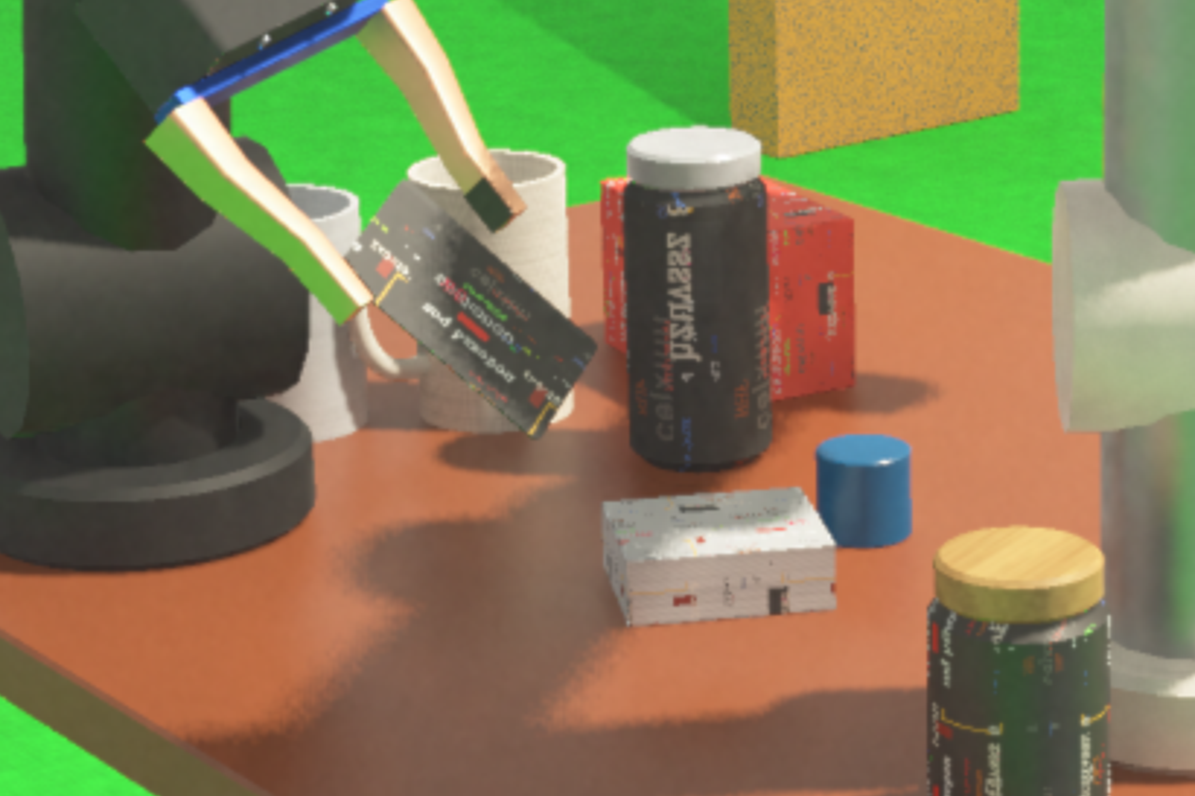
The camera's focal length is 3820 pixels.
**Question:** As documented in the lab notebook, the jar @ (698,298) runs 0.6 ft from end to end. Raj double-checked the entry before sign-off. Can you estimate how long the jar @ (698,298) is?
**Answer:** 0.6 ft

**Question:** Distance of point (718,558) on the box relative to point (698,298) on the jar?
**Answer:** 0.7 ft

